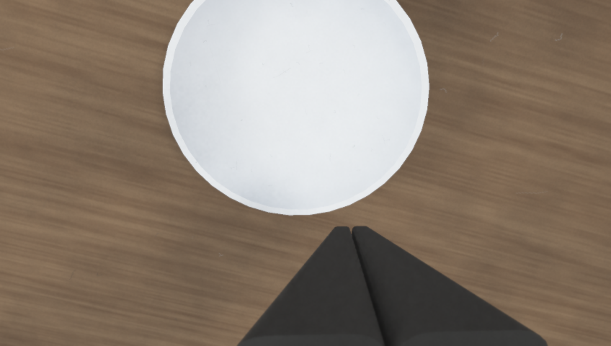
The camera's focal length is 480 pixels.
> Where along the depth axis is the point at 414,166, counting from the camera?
The camera is 244 mm from the point at 414,166.
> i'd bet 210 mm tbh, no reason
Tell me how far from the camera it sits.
Roughly 244 mm from the viewpoint.
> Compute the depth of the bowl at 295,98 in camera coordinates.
The camera is 225 mm from the bowl at 295,98.
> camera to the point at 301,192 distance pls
It's 229 mm away.
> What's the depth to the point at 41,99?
Roughly 230 mm.
